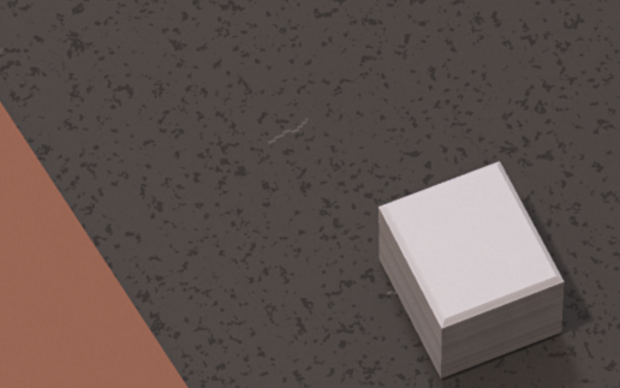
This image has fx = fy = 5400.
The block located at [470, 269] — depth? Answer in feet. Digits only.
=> 4.1
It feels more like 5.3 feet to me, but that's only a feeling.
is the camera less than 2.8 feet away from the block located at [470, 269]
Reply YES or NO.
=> NO
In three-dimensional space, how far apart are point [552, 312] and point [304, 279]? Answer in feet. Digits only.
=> 0.2
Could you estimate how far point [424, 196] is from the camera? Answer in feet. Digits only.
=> 4.2
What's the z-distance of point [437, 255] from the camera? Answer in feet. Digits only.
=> 4.2
